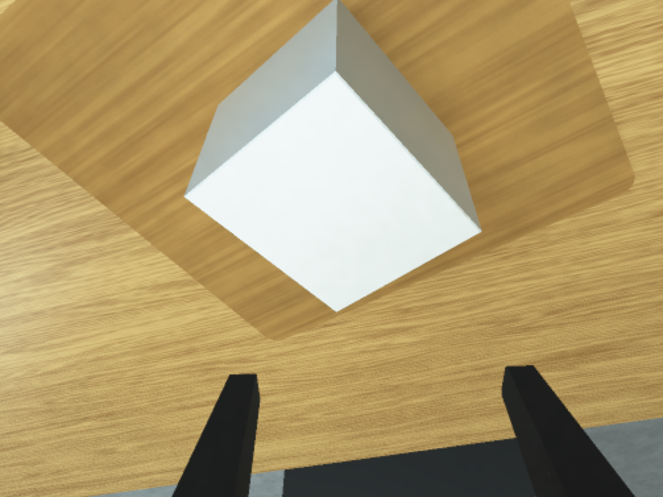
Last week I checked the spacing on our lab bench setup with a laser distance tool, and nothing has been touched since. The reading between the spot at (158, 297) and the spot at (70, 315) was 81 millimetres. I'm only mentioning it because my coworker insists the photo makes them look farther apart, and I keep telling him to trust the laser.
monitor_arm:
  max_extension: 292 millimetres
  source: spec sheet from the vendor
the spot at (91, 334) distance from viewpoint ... 443 millimetres
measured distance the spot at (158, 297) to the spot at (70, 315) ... 81 millimetres
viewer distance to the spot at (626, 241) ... 362 millimetres
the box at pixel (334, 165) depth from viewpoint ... 218 millimetres
